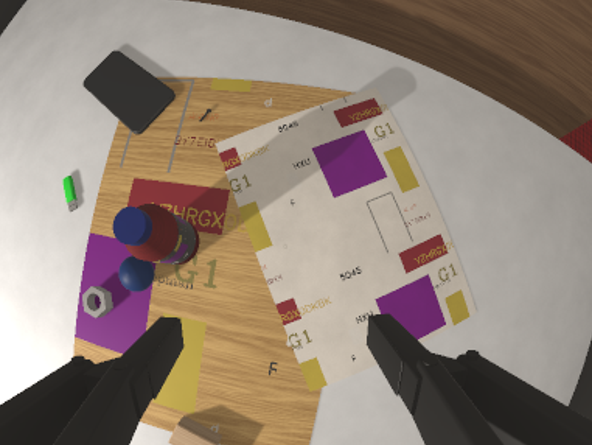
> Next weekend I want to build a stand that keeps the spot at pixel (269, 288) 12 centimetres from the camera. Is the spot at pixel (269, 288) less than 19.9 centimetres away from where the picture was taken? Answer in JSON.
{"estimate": false}
